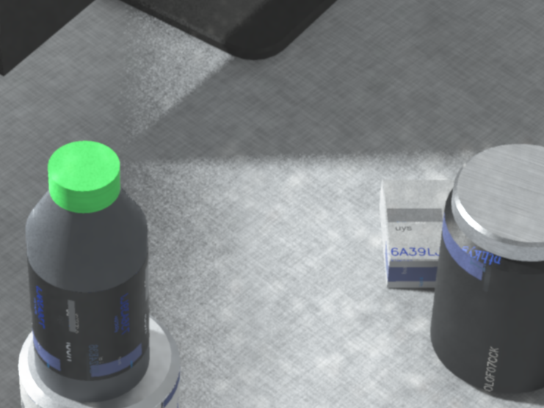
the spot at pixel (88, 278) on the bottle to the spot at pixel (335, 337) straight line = 42.1 centimeters
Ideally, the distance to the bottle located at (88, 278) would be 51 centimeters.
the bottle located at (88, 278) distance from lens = 95.3 centimeters
